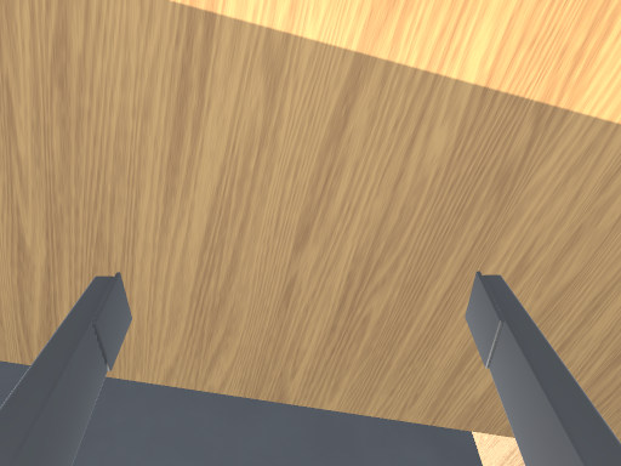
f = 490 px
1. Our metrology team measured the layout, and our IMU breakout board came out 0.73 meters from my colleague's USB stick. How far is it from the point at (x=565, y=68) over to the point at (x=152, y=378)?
0.297 meters
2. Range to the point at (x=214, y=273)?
0.277 meters
